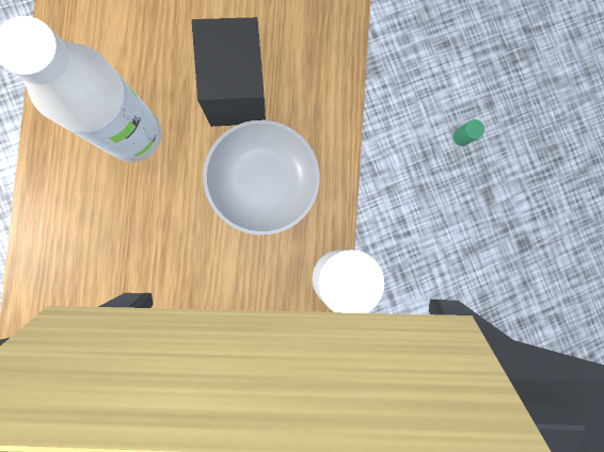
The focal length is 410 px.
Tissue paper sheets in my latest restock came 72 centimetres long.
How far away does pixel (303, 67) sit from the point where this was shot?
around 37.9 centimetres

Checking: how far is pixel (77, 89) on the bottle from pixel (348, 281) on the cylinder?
around 21.9 centimetres

